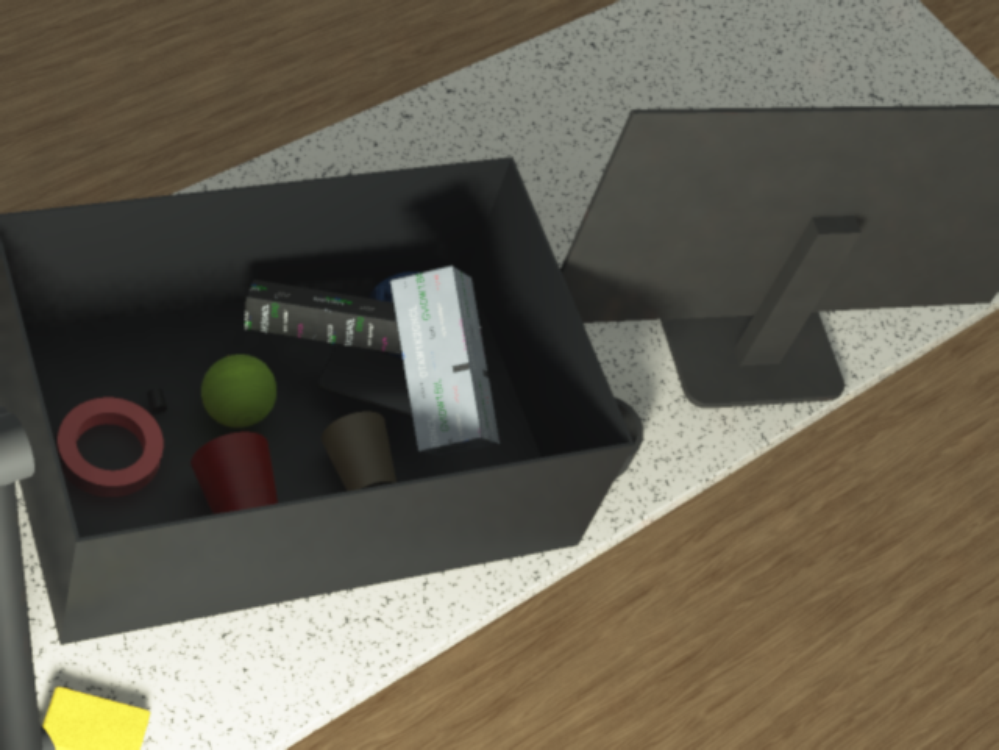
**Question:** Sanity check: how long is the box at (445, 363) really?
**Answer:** It's about 0.2 meters long.

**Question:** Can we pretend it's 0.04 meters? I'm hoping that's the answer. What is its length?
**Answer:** Probably 0.2 meters.

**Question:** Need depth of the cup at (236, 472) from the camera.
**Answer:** Roughly 2.2 meters.

